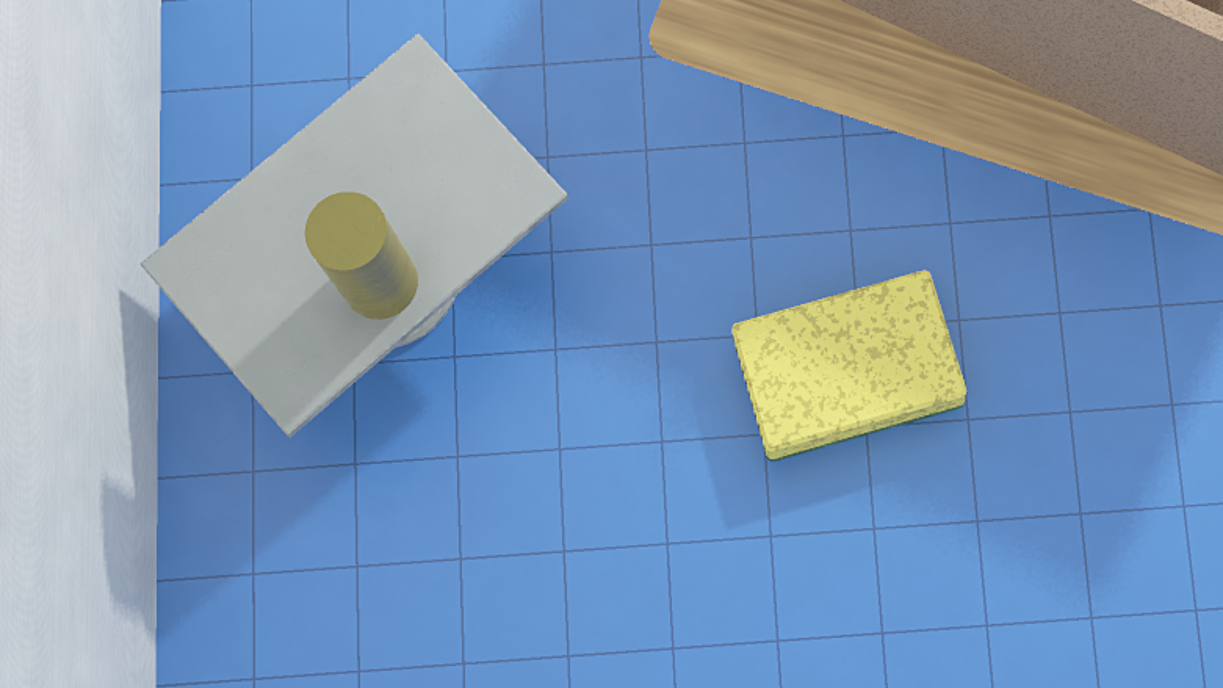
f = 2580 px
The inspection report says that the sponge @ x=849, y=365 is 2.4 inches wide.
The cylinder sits 38.8 inches from the camera.
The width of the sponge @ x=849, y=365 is 2.4 inches.
